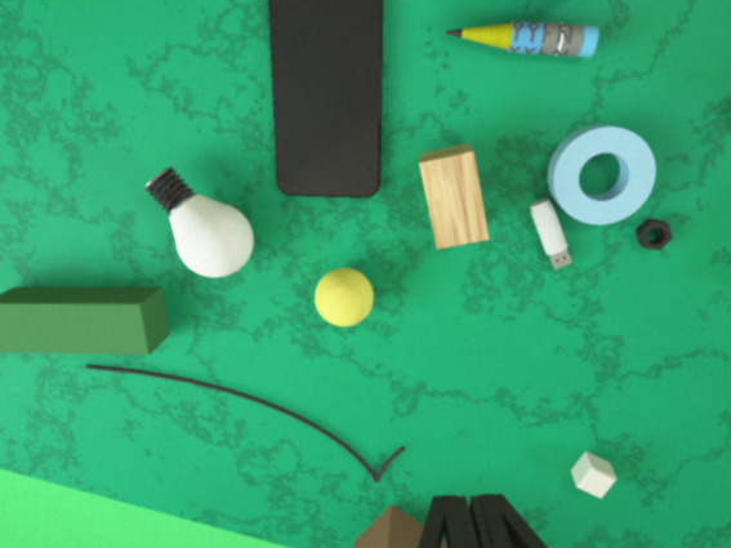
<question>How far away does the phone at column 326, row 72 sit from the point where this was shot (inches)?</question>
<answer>I'd estimate 14.4 inches.</answer>
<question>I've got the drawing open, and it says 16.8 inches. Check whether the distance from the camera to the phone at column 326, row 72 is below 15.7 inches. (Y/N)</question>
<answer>N.</answer>
